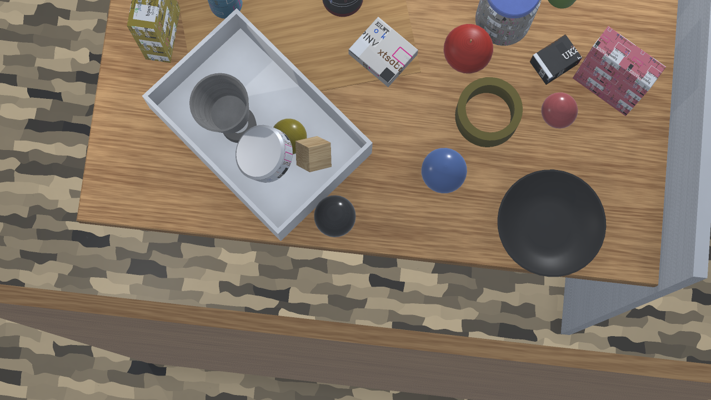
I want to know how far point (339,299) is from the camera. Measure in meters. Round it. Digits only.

2.9

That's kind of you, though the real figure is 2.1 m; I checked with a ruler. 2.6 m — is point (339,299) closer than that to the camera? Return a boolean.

True

